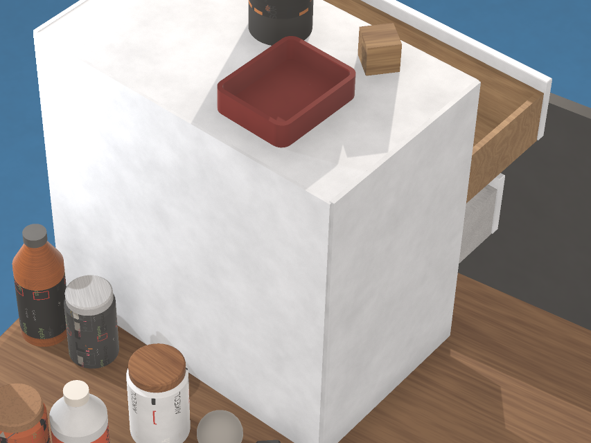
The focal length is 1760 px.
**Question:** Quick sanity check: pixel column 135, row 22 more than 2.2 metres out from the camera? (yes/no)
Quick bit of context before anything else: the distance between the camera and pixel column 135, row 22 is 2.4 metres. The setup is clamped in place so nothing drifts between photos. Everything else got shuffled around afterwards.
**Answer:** Yes

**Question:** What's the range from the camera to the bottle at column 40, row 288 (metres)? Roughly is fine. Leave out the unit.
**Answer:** 2.5

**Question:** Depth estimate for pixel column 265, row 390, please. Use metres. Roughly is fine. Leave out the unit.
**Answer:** 2.5

